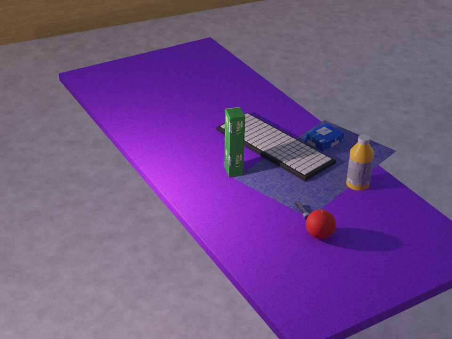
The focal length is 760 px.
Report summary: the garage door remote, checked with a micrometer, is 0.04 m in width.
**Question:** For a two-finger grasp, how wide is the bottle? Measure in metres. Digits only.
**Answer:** 0.06

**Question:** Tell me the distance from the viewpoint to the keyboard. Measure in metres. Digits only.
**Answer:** 2.17

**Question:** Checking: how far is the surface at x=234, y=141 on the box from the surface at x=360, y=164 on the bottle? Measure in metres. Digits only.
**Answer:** 0.34

